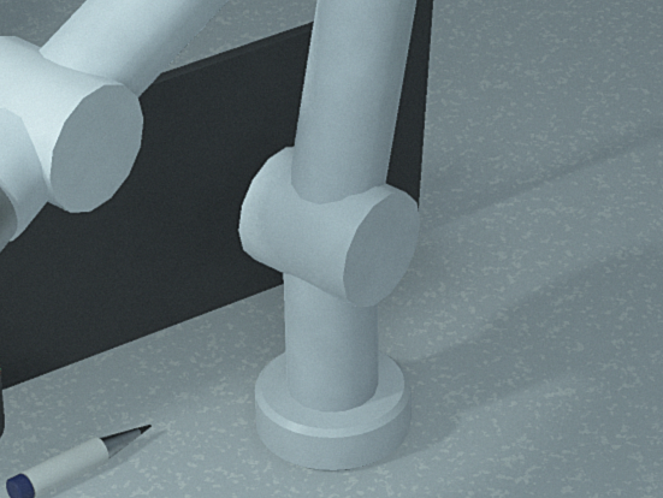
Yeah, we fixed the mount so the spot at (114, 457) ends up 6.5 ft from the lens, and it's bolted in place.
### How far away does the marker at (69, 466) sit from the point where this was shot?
6.4 ft

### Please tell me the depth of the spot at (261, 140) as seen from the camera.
6.7 ft

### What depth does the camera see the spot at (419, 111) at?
6.9 ft

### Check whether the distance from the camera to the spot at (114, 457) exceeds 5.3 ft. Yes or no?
Yes

